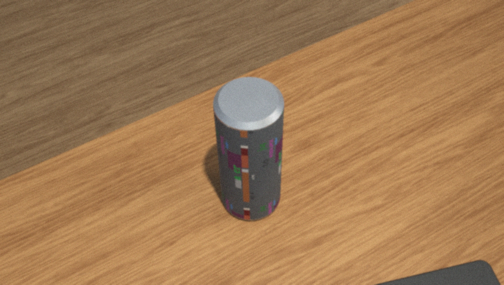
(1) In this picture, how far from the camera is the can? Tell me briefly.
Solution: Relative to the camera, the can sits at a depth of 0.461 meters.
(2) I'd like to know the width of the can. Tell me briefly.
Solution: For the can, the width is 0.051 meters.
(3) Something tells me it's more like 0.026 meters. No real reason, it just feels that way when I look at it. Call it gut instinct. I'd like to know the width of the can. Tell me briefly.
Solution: Edge to edge, the can spans 0.051 meters.
